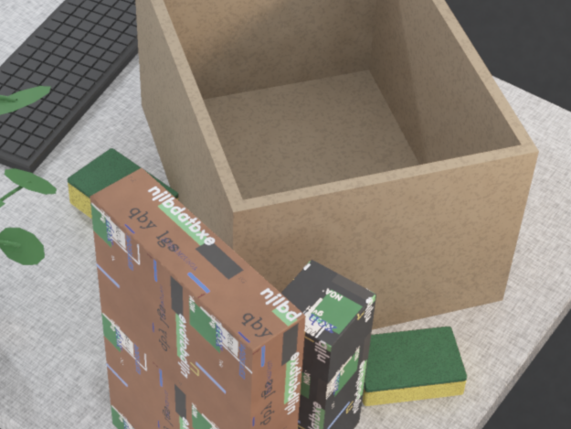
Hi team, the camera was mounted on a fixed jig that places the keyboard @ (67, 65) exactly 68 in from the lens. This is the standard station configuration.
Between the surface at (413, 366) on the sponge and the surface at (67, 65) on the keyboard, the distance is 25 in.
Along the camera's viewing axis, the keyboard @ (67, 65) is 68 in out.
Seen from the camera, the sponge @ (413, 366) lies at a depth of 55 in.
